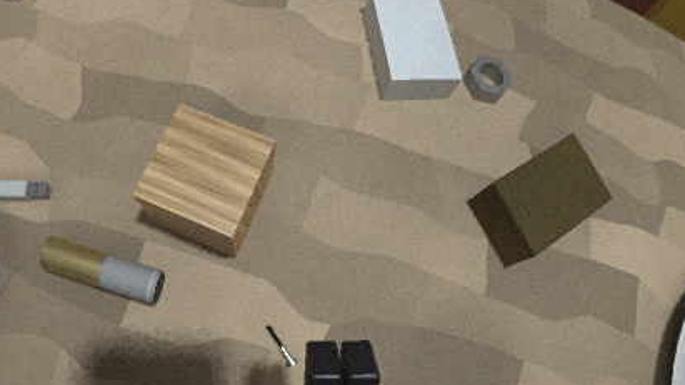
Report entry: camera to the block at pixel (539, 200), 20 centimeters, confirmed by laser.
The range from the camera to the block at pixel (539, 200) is 20 centimeters.
